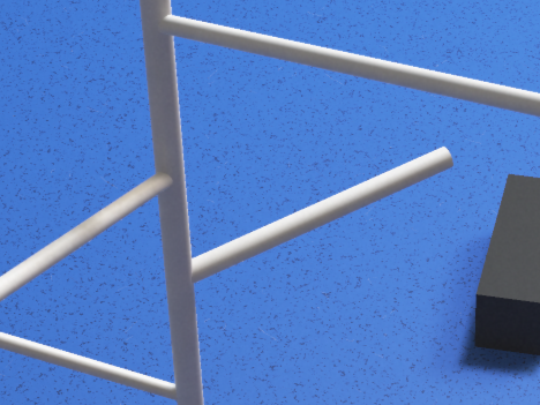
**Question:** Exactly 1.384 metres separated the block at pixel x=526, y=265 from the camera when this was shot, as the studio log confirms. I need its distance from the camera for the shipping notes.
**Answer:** That's given as 1.384 metres.

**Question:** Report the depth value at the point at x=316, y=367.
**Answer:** The depth is 1.386 metres.

